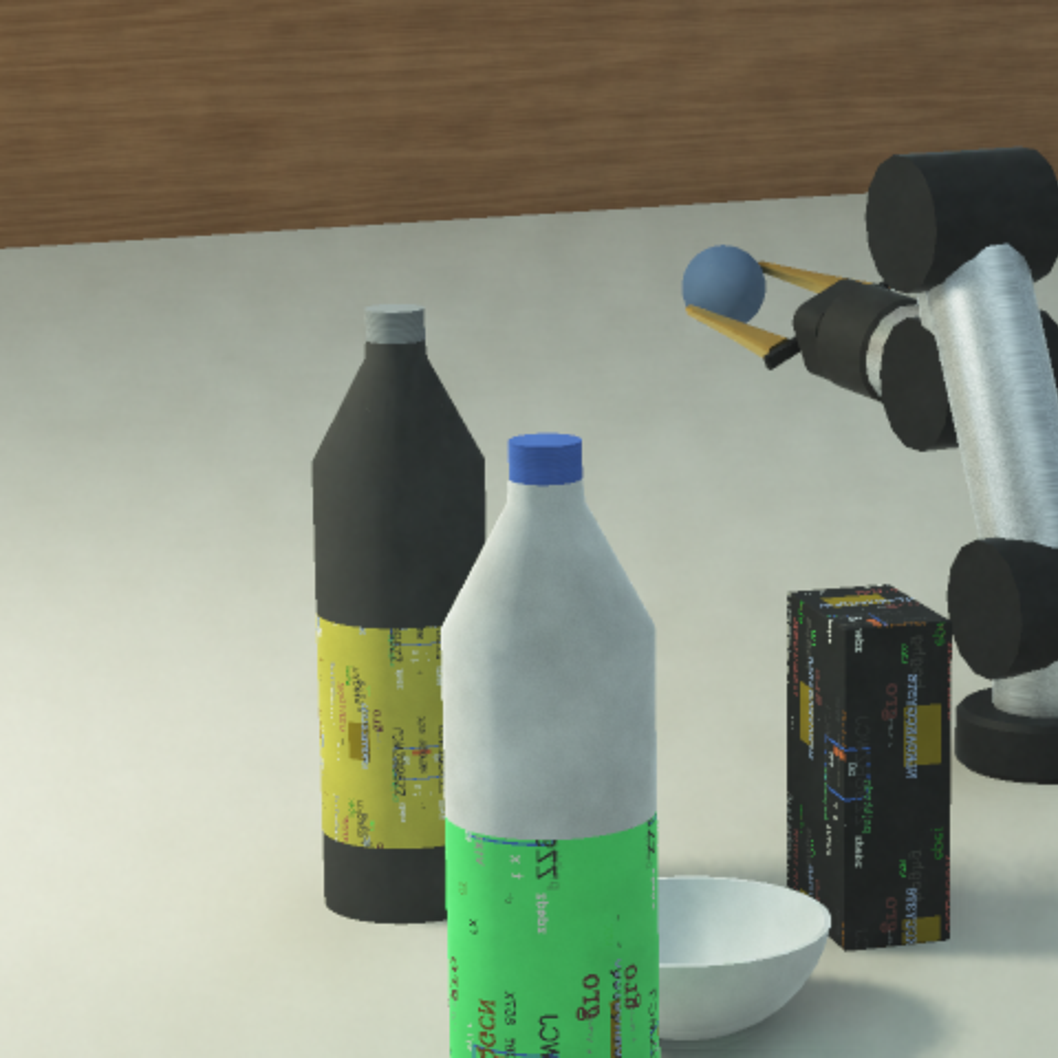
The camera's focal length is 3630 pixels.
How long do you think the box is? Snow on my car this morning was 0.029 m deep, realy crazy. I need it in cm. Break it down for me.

Depth ≈ 182.6 cm
Edges: (869, 587), (869, 948)
Apparent size = 948 - 587 = 361 px
Physical size = depth · apparent size / focal length = 182.6 · 361 / 3630 = 18.2 cm
